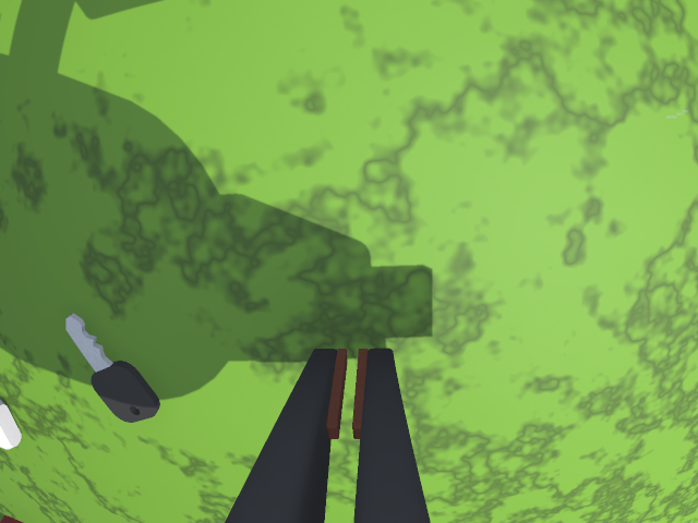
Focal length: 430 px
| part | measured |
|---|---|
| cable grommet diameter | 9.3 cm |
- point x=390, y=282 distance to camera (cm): 10.2
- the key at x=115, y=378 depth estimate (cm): 11.8
